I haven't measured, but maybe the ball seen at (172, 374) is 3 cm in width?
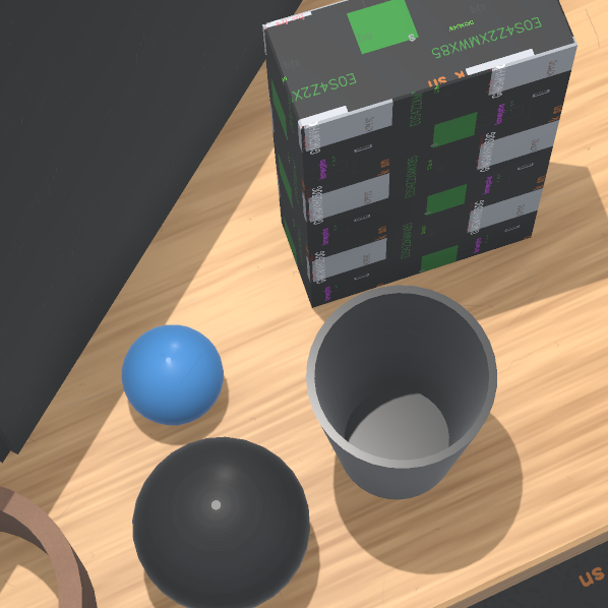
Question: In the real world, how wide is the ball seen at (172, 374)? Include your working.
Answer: Distance ~ 76.4 cm
Endpoints: (122, 374), (223, 374)
Size in the image = 223 - 122 = 101 px
Focal length ~ 1960 px
True size = distance * size in the image / focal length = 76.4 * 101 / 1960 = 3.9 cm
